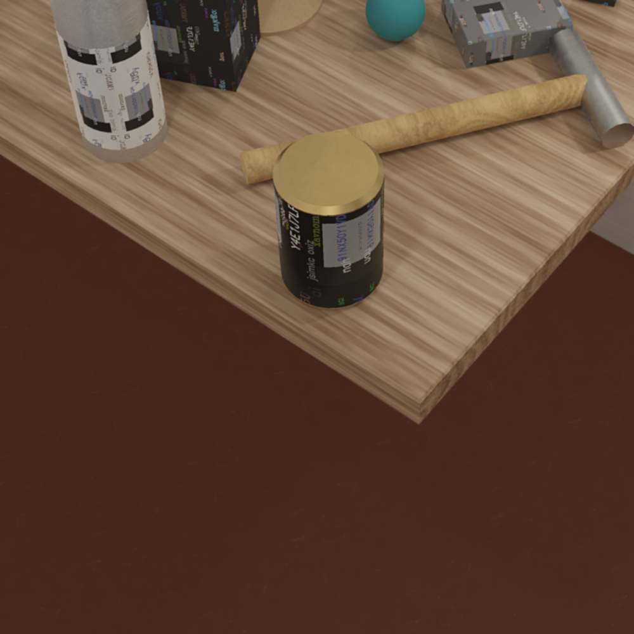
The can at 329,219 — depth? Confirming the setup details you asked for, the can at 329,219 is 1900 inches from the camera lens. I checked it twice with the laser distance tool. That 1900 inches doesn't fit this picture. I'd estimate 35 inches.
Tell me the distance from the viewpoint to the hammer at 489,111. approx. 41.4 inches
